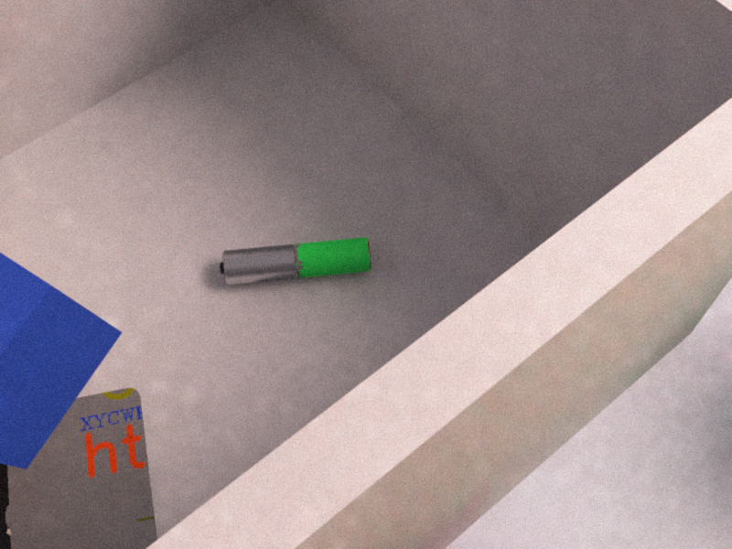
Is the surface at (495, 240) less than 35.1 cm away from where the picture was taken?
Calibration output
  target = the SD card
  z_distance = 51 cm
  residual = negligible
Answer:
yes
